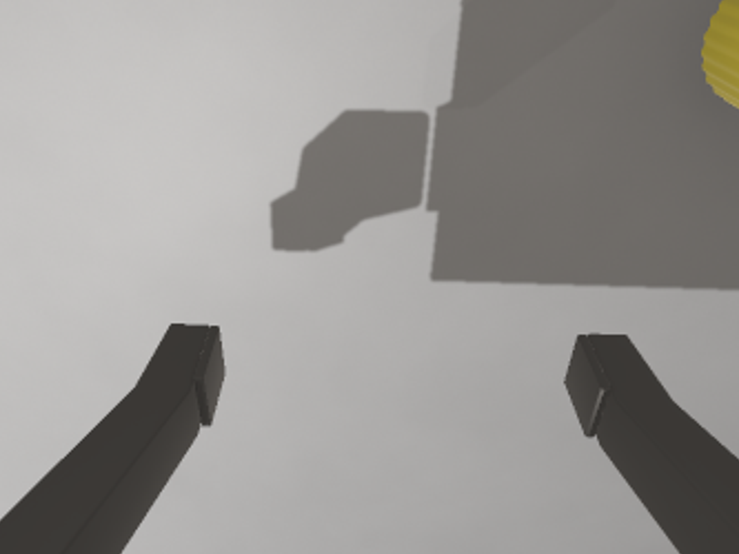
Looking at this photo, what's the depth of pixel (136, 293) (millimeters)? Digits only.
187
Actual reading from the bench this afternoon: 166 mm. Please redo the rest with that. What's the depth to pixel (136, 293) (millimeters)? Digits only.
166
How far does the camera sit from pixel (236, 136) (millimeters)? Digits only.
143
